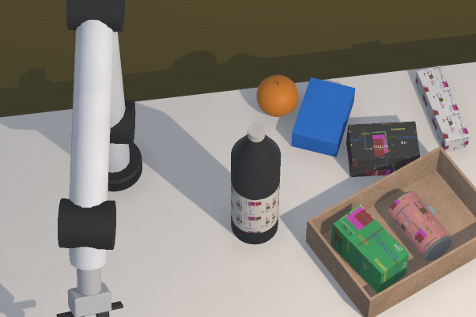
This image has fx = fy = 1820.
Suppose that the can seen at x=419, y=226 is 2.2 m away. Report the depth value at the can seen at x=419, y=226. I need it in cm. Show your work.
Distance from the camera ≈ 220.0 cm (from the question)
There's nothing to calculate: the depth is 220.0 cm.
